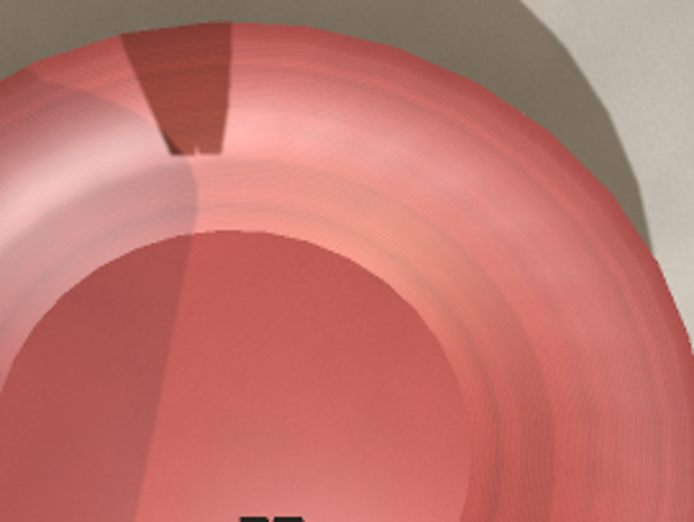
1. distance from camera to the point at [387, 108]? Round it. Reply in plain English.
The camera sees the point at [387, 108] at a depth of 0.15 metres.
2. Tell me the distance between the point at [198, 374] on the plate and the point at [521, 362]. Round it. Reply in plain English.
Measured point to point, the point at [198, 374] on the plate and the point at [521, 362] are 0.06 metres apart.
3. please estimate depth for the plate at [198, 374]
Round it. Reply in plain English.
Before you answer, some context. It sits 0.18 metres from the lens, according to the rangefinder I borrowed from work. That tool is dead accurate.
The plate at [198, 374] has a depth from the camera of 0.18 metres.
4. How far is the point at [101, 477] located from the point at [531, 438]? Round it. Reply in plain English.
In the real scene, the point at [101, 477] and the point at [531, 438] are separated by 0.09 metres, point to point.
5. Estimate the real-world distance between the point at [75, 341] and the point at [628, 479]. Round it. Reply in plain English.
The straight-line distance between the point at [75, 341] and the point at [628, 479] is 0.12 metres.
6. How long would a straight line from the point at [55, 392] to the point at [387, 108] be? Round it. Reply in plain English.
The direct distance between the point at [55, 392] and the point at [387, 108] works out to 0.09 metres.
